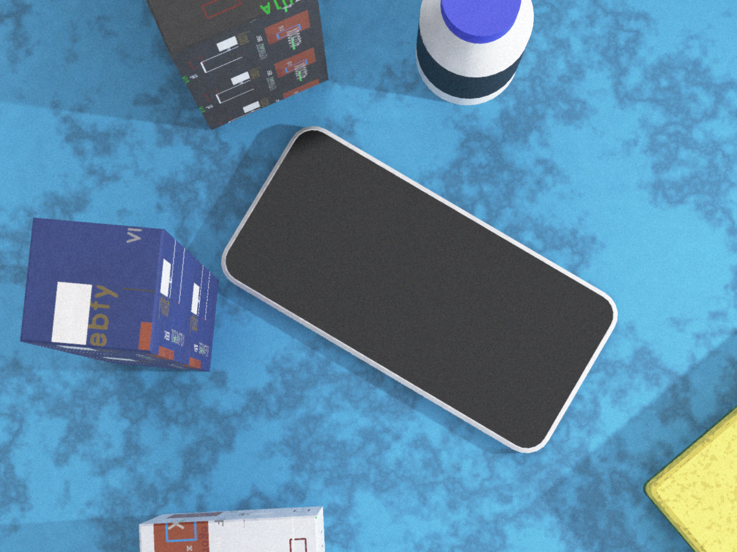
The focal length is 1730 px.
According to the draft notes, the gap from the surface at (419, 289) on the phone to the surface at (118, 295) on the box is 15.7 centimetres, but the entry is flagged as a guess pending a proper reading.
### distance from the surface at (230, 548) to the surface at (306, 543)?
It's about 2.9 centimetres.

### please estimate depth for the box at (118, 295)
It's 54.3 centimetres away.

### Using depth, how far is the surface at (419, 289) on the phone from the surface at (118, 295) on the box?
I get 21.1 centimetres.

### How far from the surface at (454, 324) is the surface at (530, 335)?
That's roughly 3.2 centimetres.

